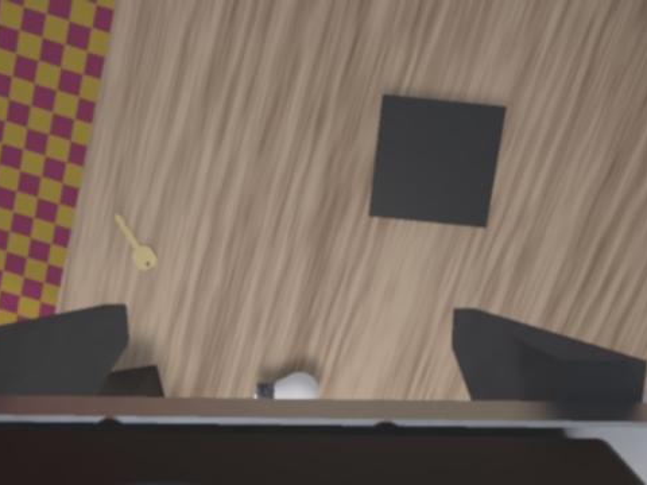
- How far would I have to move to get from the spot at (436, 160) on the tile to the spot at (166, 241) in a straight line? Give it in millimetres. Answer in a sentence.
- It's about 229 mm.
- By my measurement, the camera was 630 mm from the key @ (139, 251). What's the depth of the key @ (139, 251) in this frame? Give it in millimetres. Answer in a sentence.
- The camera is 630 mm from the key @ (139, 251).
